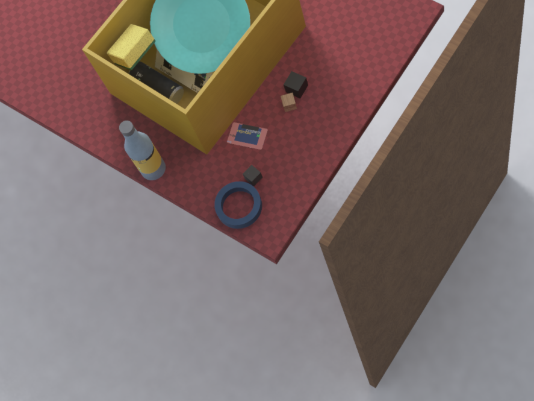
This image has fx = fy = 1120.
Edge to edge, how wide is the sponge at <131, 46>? 0.07 metres
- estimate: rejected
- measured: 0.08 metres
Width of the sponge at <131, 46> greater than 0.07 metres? Yes
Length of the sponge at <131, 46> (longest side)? 0.12 metres
